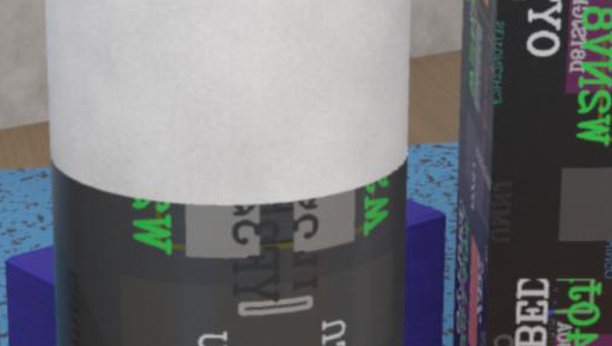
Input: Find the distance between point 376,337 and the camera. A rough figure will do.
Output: 42 centimetres
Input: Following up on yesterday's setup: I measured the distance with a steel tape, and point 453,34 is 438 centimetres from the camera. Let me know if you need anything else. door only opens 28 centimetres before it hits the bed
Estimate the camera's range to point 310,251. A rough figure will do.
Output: 40 centimetres
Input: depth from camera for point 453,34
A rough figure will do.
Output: 438 centimetres
